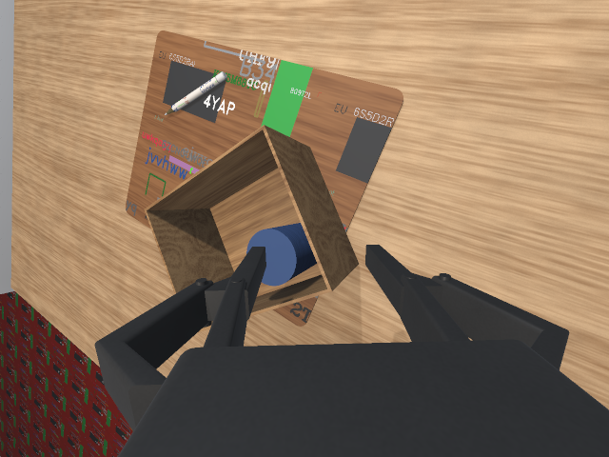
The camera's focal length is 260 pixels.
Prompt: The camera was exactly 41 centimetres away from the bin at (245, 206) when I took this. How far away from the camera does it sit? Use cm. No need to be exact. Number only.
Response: 41

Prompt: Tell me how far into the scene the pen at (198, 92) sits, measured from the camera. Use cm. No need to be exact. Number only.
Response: 42

